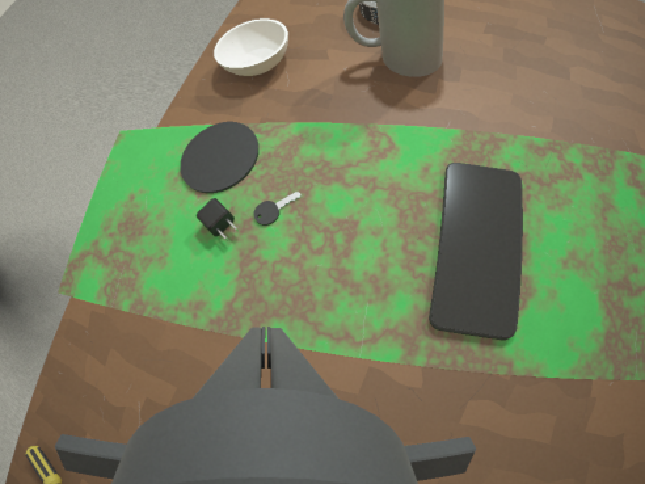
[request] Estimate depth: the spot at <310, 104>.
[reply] Approx. 0.409 m.
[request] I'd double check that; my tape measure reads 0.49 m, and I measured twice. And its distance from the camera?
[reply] 0.49 m.
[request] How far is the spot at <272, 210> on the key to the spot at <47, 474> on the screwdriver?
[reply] Approx. 0.425 m.
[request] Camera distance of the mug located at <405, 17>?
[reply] Approx. 0.394 m.
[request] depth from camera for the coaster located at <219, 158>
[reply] Approx. 0.474 m.
